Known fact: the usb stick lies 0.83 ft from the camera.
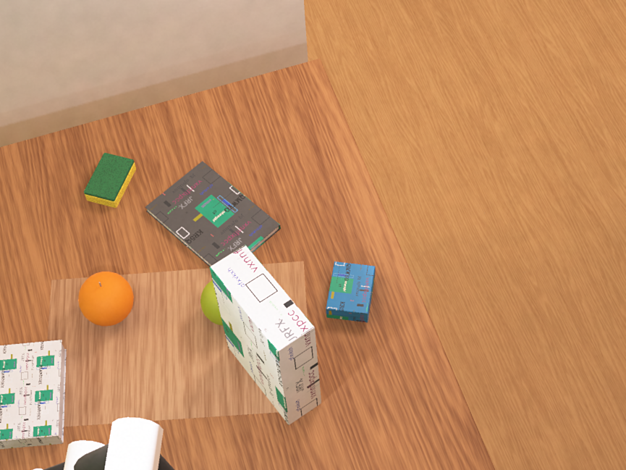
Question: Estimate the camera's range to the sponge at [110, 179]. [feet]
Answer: 6.1 ft

